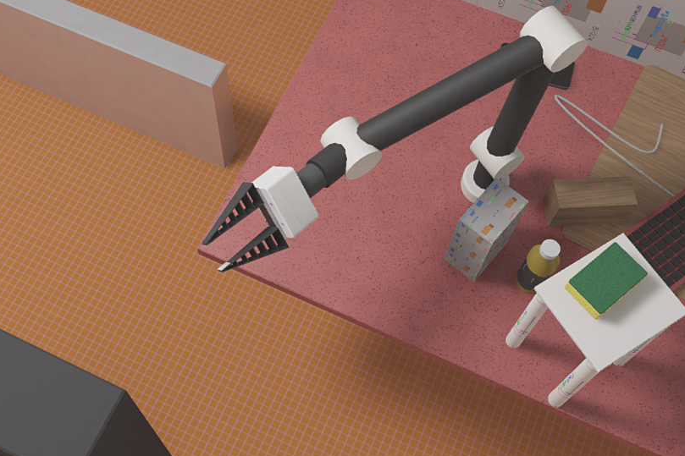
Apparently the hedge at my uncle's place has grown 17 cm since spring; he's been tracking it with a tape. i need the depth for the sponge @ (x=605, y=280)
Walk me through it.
Actual size ≈ 6.3 cm
Opposite edges: (590, 262), (621, 297)
Size in the image = sqrt((621 - 590)^2 + (297 - 262)^2) = 47 px
Focal length ≈ 900 px
Depth = focal length * actual size / size in the image = 900 * 6.3 / 47 = 120.6 cm
